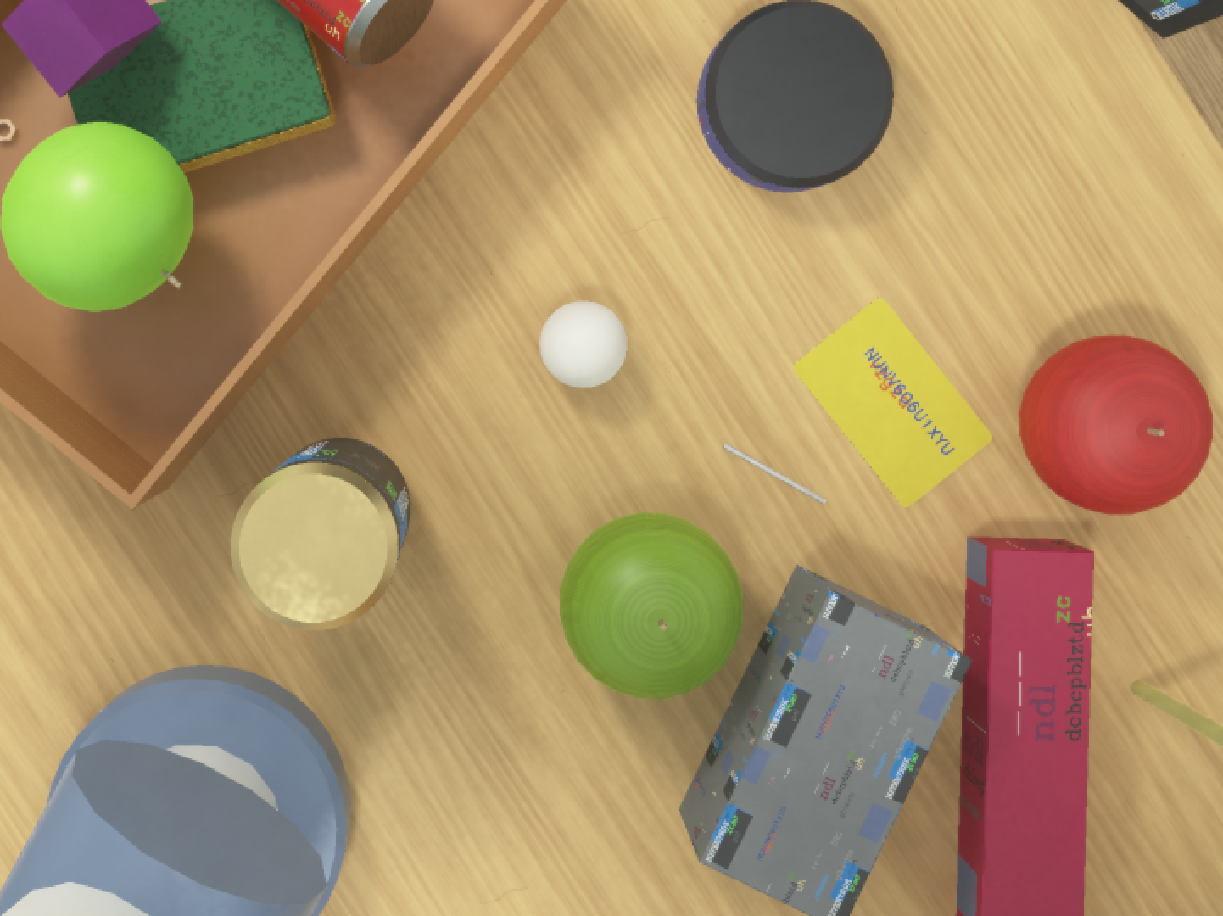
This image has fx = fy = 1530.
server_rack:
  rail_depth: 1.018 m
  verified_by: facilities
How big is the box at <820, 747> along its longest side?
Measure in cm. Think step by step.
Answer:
Depth ≈ 64.7 cm
Edges: (752, 886), (886, 608)
Span in the image = √((886 - 752)² + (886 - 608)²) = 309 px
True span = depth × span in the image / focal length = 64.7 × 309 / 1530 = 13.1 cm
